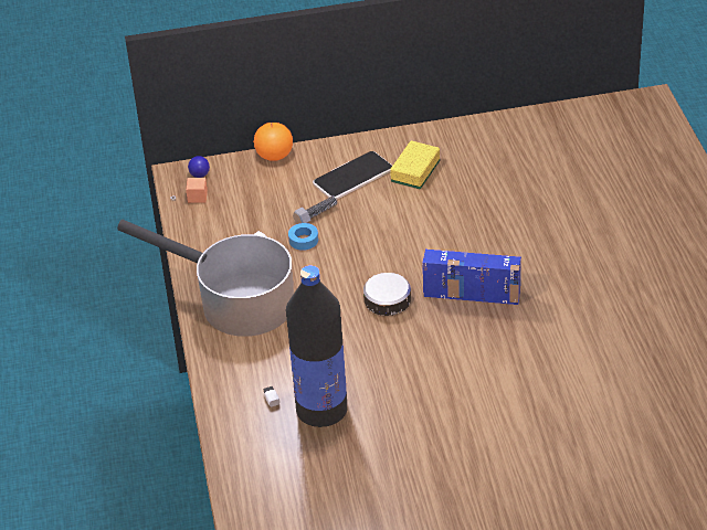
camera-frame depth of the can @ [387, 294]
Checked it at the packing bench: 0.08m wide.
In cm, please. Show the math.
Real size ≈ 8.0 cm (given)
Opposite edges: (363, 294), (410, 294)
Size in pixels = 410 - 363 = 47 px
Focal length ≈ 1750 px
Depth = focal length * real size / size in pixels = 1750 * 8.0 / 47 = 297.9 cm
